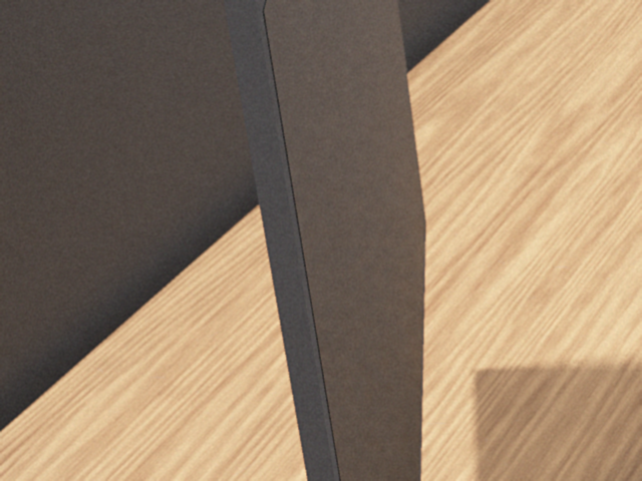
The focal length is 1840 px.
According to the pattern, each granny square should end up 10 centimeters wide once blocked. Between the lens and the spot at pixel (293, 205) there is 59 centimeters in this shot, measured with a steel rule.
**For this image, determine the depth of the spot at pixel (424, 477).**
Approximately 123.2 centimeters

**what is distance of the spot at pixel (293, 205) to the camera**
59 centimeters

